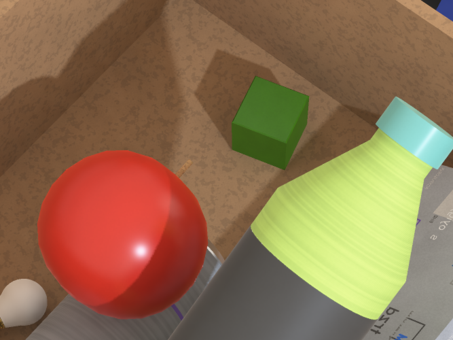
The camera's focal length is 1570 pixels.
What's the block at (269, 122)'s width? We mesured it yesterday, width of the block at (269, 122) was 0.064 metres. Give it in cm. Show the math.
Physical size ≈ 6.4 cm (from the question)
Answer: 6.4 cm
